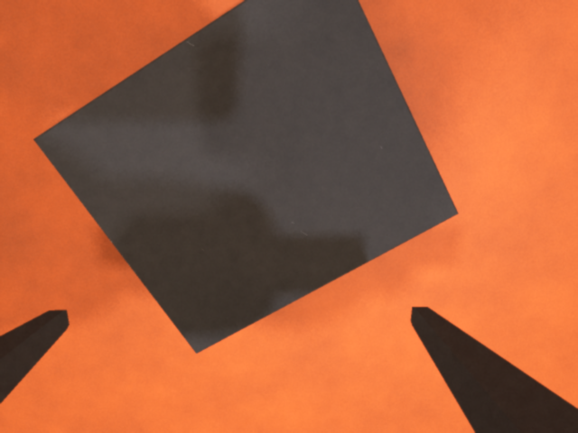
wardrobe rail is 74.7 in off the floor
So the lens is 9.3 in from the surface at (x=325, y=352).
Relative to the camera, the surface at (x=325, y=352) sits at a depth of 9.3 in.
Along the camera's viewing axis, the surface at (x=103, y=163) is 6.1 in out.
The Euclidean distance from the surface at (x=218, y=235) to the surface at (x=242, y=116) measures 2.1 in.
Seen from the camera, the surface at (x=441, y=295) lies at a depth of 8.9 in.
